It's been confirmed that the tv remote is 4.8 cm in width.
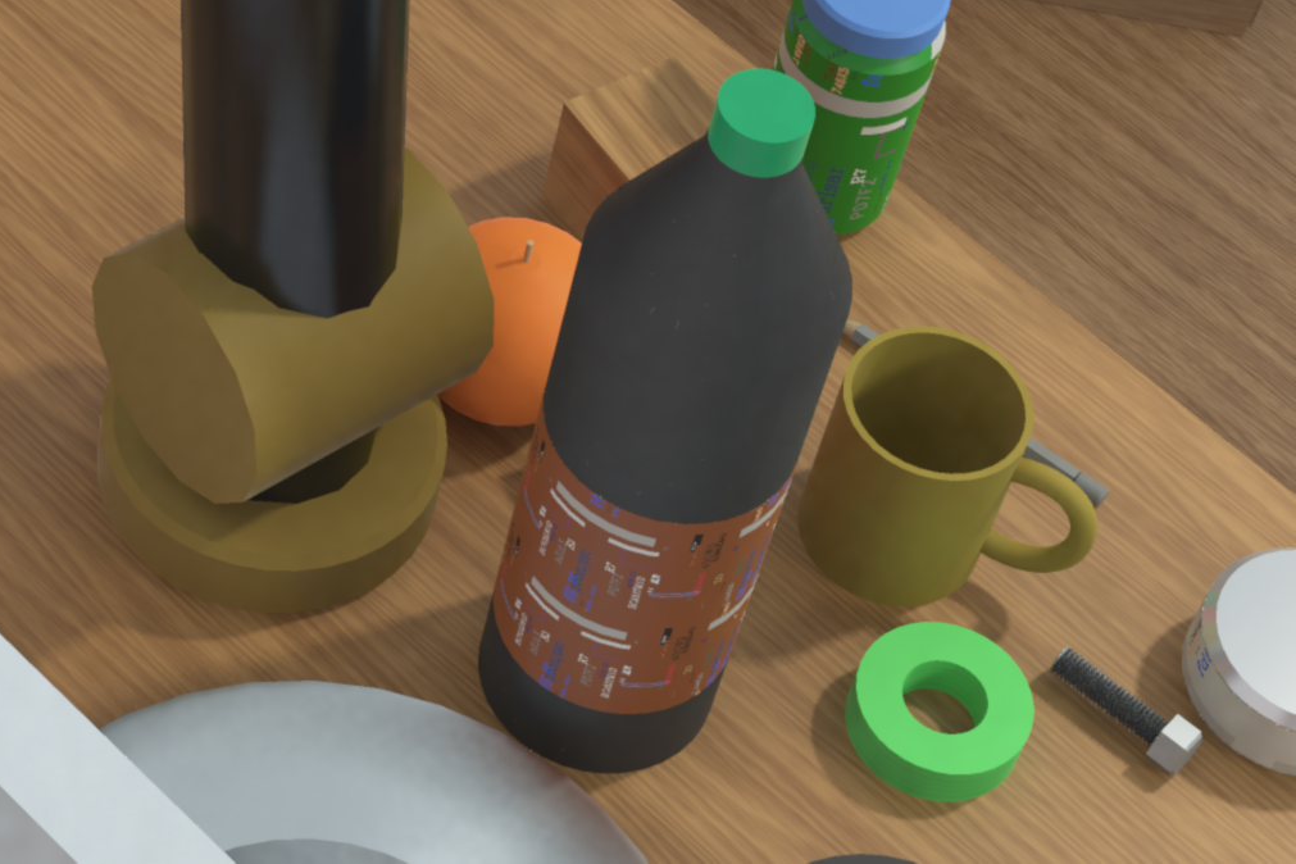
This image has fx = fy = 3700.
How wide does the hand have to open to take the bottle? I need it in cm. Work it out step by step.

Depth ≈ 120.7 cm
Opposite edges: (544, 386), (800, 452)
Size in the image = sqrt((800 - 544)^2 + (452 - 386)^2) = 264 px
Real size = depth * size in the image / focal length = 120.7 * 264 / 3700 = 8.6 cm
